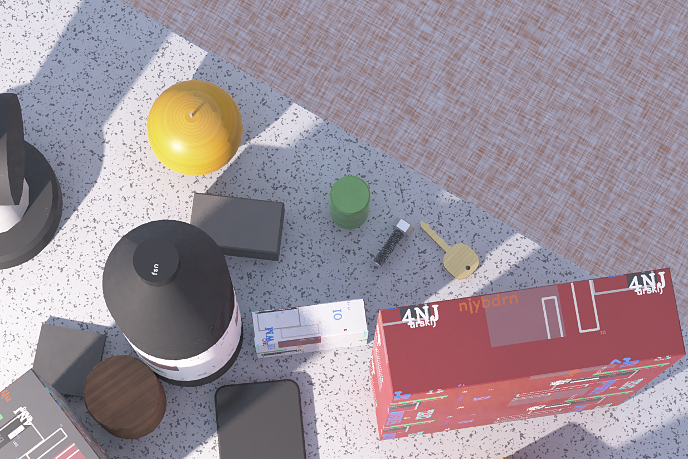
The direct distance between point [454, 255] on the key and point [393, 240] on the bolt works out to 0.05 metres.
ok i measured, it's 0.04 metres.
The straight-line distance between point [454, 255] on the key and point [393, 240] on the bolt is 0.04 metres.
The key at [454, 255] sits 1.18 metres from the camera.
